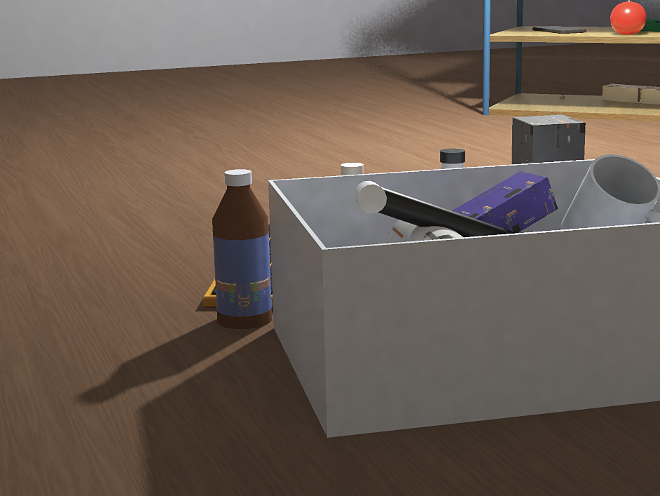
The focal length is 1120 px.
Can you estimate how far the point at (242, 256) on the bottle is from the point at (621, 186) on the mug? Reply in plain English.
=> It's about 41.5 cm.
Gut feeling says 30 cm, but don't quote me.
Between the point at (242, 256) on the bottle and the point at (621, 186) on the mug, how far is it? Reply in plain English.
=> It's about 41.5 cm.
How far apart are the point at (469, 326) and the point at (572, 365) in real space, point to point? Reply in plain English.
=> Estimated: 10.8 cm.
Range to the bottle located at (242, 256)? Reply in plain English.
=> 123.7 cm from the camera.
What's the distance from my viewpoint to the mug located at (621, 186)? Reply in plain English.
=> About 109.5 cm from the camera.
